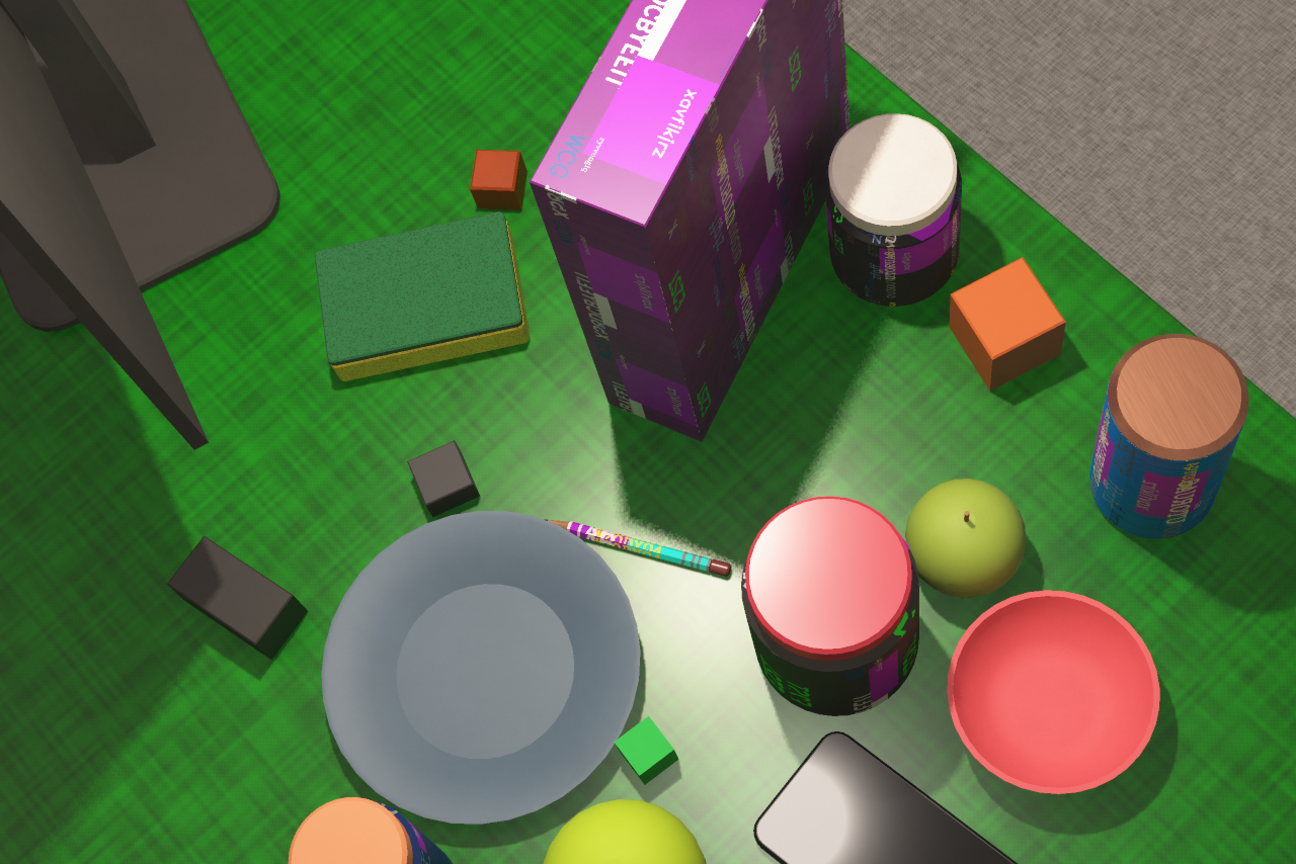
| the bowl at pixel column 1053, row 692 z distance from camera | 105.5 cm. |
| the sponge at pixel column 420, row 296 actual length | 11.3 cm. |
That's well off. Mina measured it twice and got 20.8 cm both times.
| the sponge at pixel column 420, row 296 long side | 20.8 cm. |
